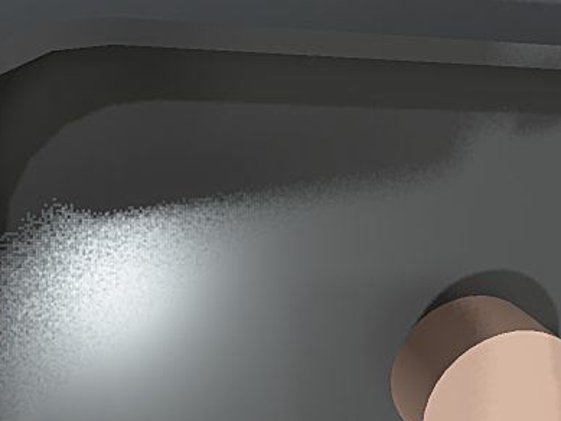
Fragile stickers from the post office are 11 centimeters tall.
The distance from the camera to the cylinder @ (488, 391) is 15.1 centimeters.
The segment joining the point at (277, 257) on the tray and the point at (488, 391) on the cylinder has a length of 6.2 centimeters.
